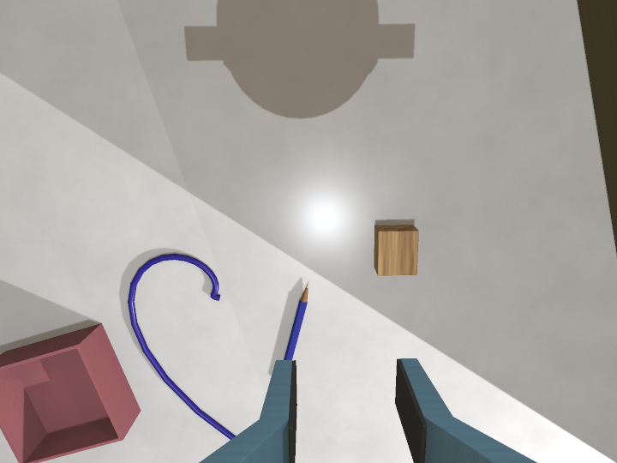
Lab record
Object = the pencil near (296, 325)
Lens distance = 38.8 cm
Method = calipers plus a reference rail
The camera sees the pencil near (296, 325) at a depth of 38.8 cm.
